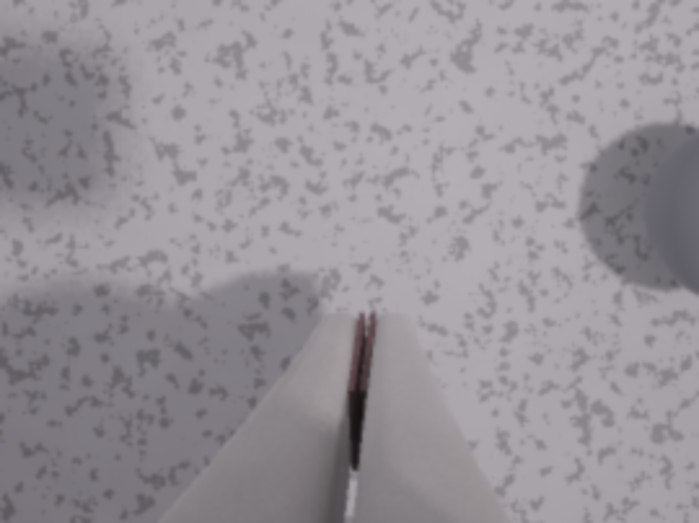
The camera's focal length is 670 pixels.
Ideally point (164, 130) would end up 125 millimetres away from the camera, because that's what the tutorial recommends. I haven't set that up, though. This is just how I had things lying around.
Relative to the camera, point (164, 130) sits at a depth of 159 millimetres.
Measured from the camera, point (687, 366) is 160 millimetres away.
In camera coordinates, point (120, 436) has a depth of 174 millimetres.
